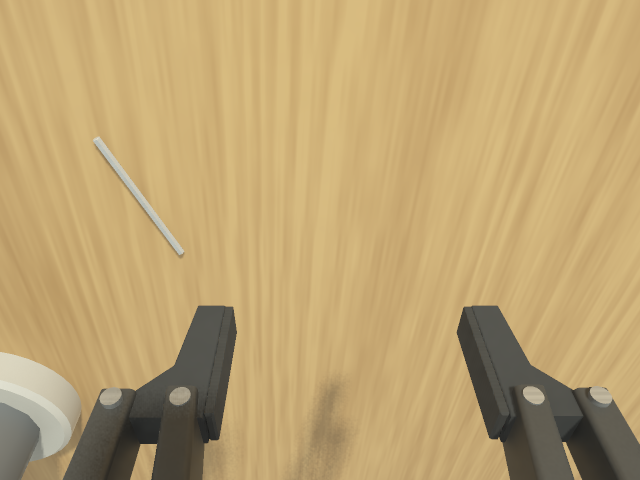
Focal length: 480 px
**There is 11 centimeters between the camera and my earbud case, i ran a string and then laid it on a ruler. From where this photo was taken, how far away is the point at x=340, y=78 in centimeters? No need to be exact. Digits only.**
18

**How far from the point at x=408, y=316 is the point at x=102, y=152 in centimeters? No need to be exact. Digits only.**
17

